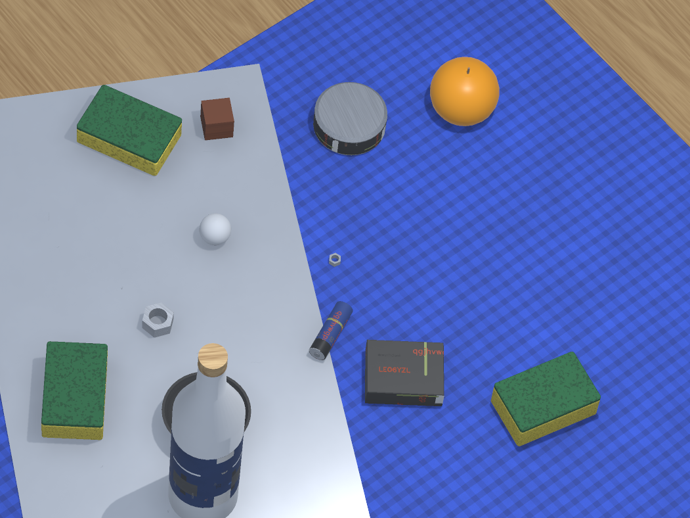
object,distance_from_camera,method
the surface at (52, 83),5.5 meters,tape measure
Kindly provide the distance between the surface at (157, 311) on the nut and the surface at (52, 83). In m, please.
1.19 meters
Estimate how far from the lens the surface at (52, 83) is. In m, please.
5.5 meters
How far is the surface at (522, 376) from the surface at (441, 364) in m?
0.11 meters
